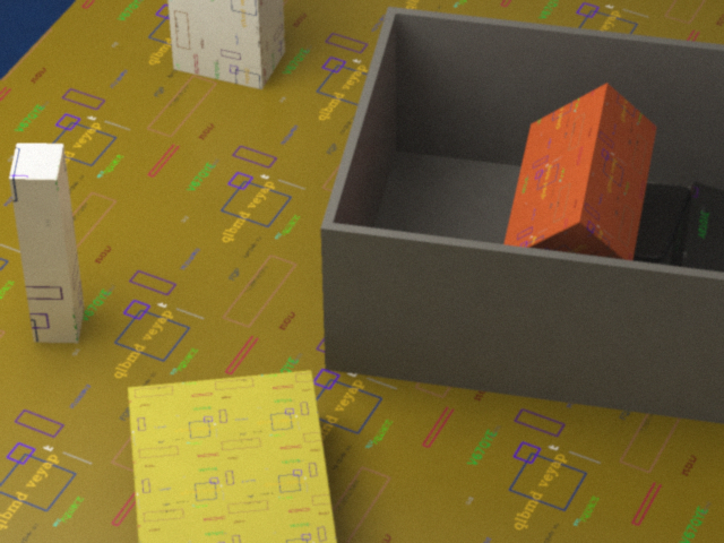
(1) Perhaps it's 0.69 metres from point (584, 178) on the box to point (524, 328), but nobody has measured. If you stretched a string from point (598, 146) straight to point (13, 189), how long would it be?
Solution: 0.5 metres
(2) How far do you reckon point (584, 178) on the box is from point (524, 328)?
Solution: 0.14 metres
